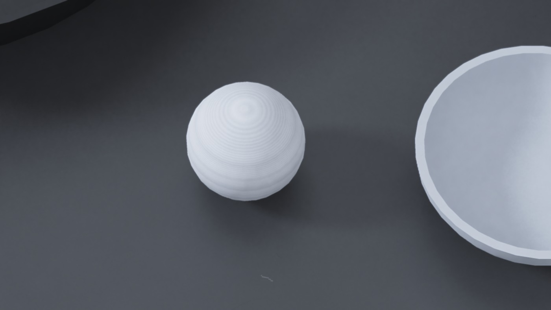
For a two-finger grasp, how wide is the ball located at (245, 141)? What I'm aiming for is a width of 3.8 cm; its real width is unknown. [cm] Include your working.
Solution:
Depth ~ 63.3 cm
Edges: (192, 114), (298, 167)
Size in pixels = sqrt((298 - 192)**2 + (167 - 114)**2) = 119 px
Focal length ~ 1910 px
Actual size = depth * size in pixels / focal length = 63.3 * 119 / 1910 = 3.9 cm
